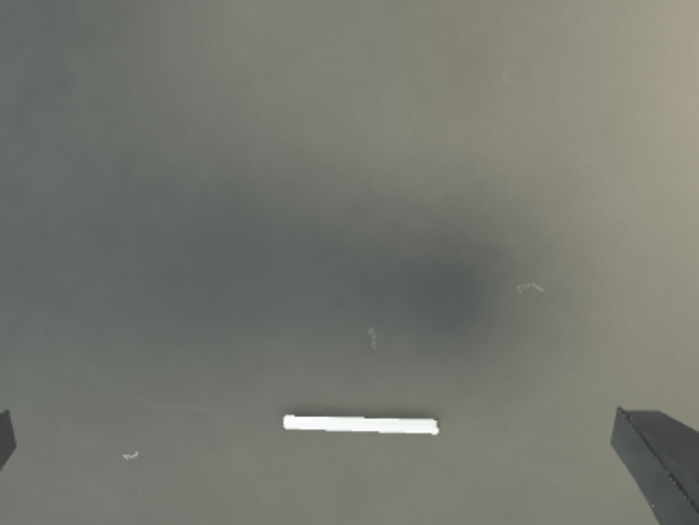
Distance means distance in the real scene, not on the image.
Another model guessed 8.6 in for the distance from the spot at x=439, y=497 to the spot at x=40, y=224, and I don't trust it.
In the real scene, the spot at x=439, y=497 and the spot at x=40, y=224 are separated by 5 in, point to point.
